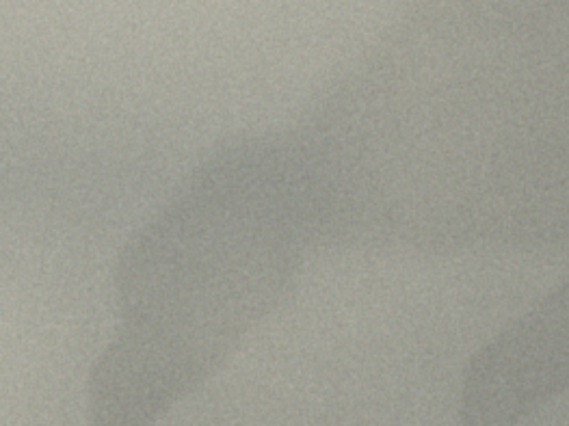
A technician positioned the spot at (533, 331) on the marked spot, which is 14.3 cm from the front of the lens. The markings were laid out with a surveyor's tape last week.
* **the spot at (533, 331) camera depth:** 14.3 cm
